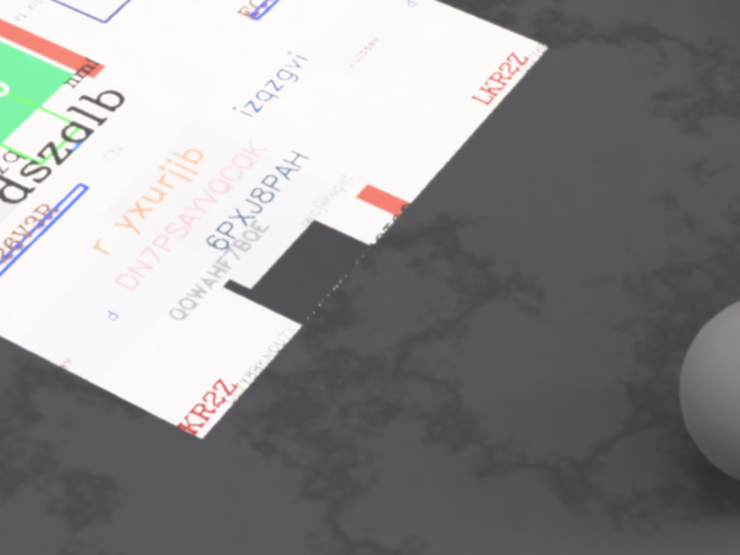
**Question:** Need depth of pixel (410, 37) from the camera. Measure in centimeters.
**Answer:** Somewhere near 92 cm.

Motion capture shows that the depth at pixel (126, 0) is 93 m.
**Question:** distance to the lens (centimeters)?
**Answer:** 93 m can't be right. It looks like about 93 cm.

